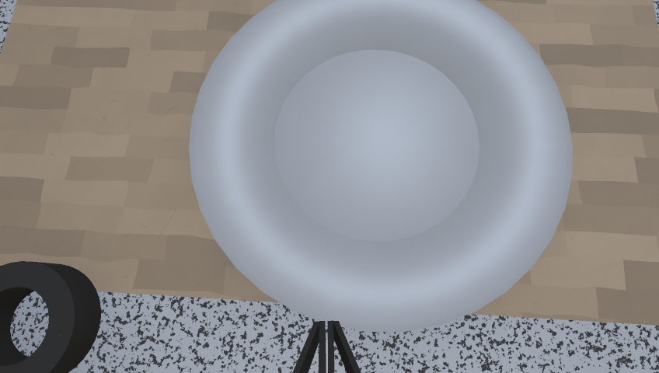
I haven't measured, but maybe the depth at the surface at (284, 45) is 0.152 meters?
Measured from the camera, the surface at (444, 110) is 0.202 meters away.
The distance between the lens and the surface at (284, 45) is 0.206 meters.
